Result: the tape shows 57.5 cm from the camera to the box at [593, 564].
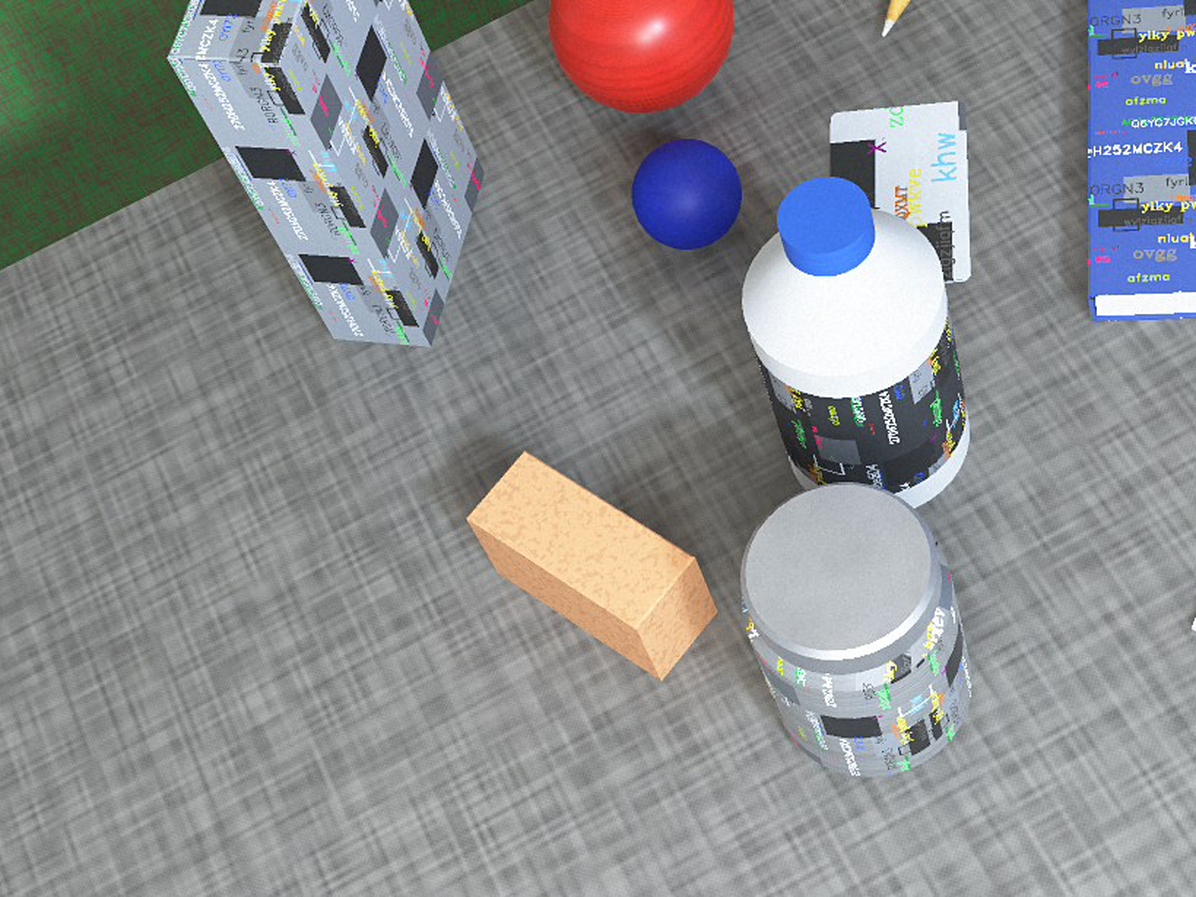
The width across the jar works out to 4.6 cm.
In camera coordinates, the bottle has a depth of 54 cm.
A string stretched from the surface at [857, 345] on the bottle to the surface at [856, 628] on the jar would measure 7 cm.
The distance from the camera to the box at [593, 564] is 57.5 cm.
